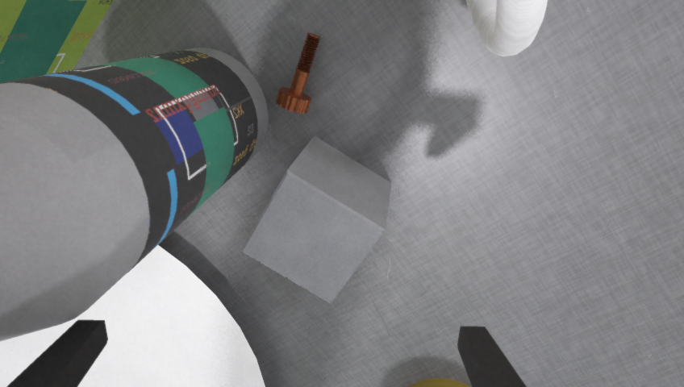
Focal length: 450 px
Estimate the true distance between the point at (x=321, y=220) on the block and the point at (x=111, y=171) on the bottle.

Taking depth into account, the point at (x=321, y=220) on the block and the point at (x=111, y=171) on the bottle are 80 mm apart.

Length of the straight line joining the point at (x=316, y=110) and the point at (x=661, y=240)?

Between the point at (x=316, y=110) and the point at (x=661, y=240), the distance is 163 mm.

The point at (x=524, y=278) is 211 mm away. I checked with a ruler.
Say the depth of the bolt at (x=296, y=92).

The scene depth at the bolt at (x=296, y=92) is 184 mm.

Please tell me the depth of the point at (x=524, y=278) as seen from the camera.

The z-distance from the camera to the point at (x=524, y=278) is 211 mm.

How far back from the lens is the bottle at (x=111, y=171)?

The camera is separated from the bottle at (x=111, y=171) by 99 mm.

